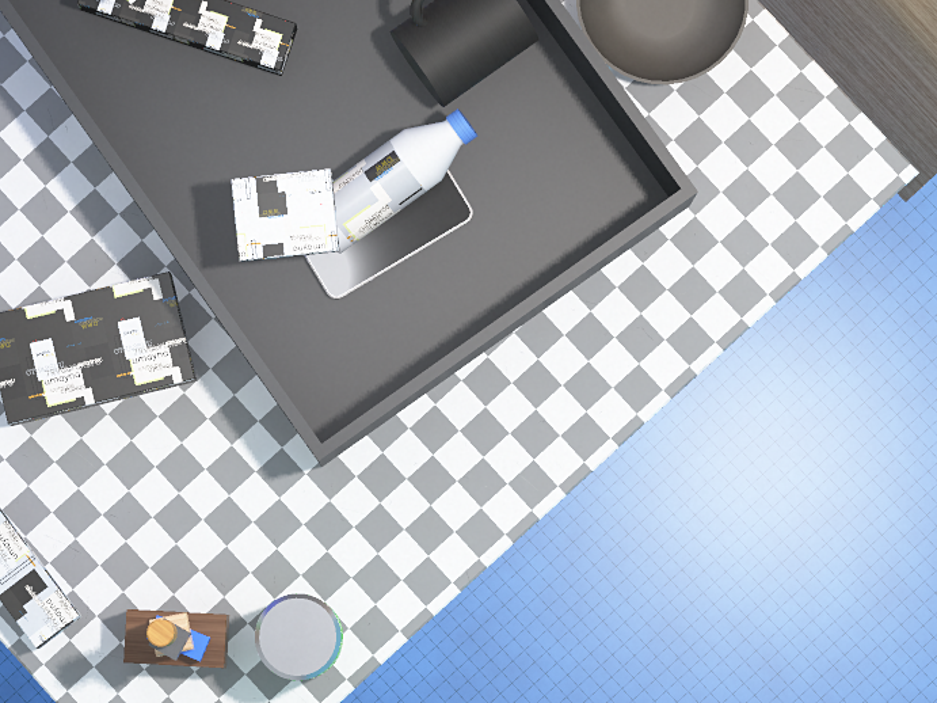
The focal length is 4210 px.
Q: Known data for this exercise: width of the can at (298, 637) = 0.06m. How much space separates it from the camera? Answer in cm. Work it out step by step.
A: Actual size = 6.0 cm (given)
Opposite edges: (255, 636), (342, 636)
Apparent size = 342 - 255 = 87 px
Depth = focal length × actual size / apparent size = 4210 × 6.0 / 87 = 290.3 cm
